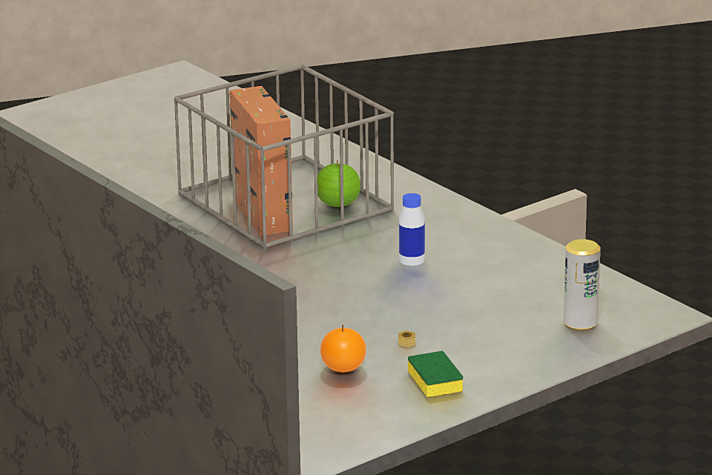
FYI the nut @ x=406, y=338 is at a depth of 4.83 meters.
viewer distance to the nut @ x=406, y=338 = 4.83 meters.
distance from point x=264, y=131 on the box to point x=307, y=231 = 0.25 meters.
